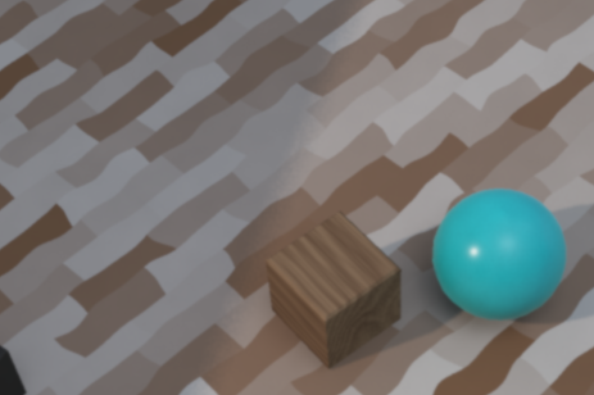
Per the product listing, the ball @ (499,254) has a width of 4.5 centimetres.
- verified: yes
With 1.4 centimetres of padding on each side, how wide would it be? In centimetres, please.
7.3 centimetres.
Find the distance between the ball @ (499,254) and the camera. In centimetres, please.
44.6 centimetres.
